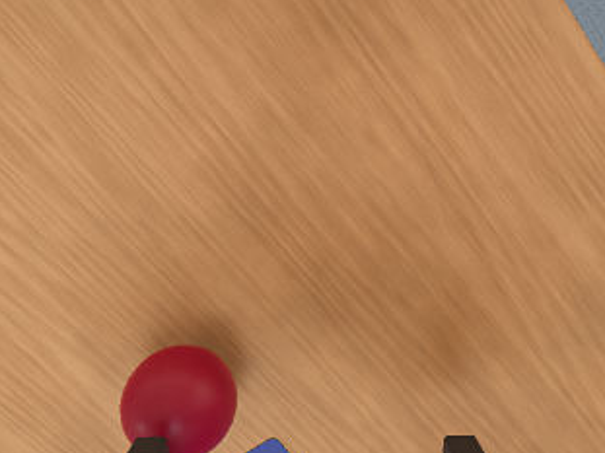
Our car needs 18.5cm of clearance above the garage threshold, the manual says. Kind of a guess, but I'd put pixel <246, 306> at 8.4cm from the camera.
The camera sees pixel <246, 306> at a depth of 16cm.
